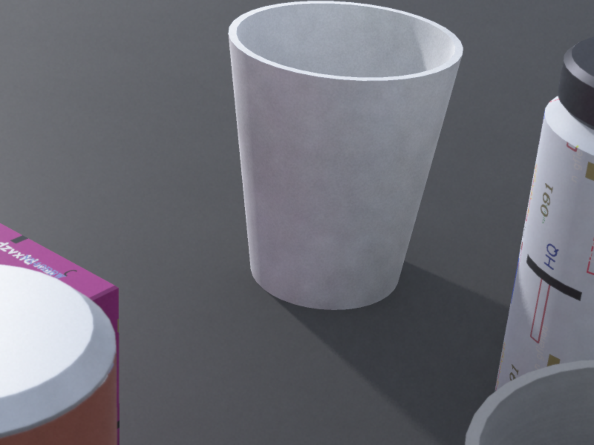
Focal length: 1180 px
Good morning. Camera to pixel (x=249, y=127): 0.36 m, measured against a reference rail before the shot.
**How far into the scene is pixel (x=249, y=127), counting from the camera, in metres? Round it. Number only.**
0.36

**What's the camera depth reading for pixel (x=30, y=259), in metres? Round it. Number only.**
0.28

